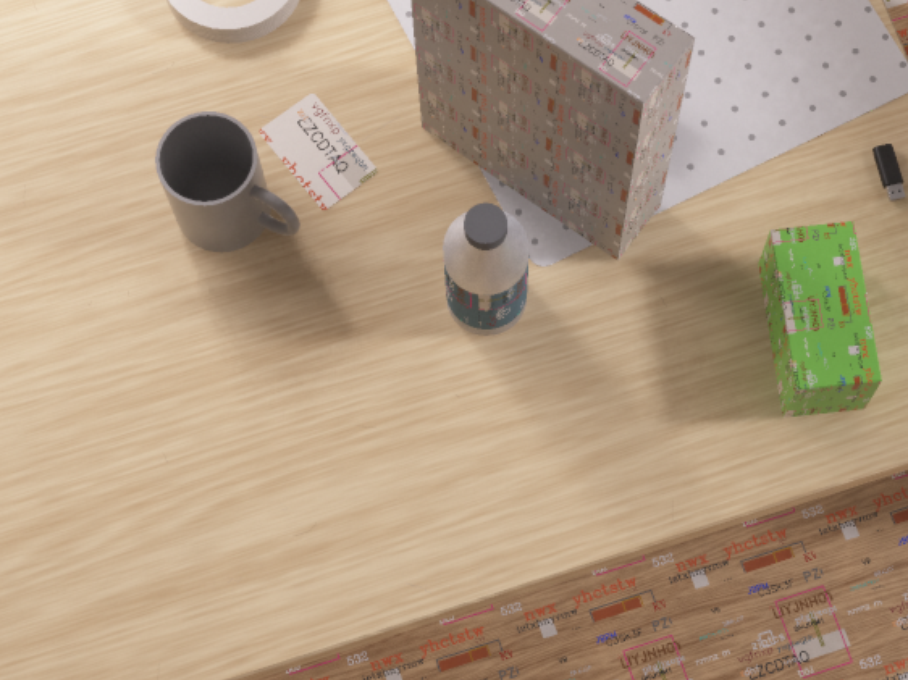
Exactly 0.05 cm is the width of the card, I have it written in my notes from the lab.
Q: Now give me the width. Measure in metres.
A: Roughly 0.05 meters. The 0.05 cm figure must have the wrong number or unit.
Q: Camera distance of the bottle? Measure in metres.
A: 1.41 meters.
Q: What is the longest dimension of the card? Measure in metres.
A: 0.08 meters.
